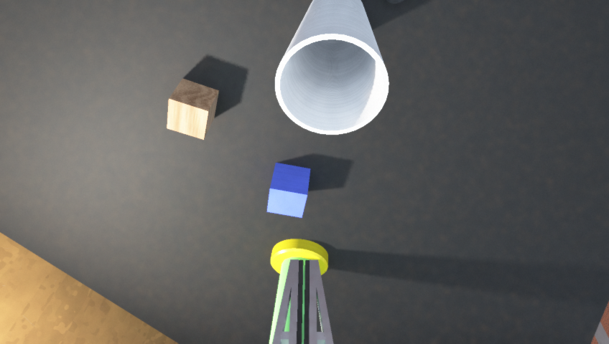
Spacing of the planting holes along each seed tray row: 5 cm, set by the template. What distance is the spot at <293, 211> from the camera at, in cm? 40.5
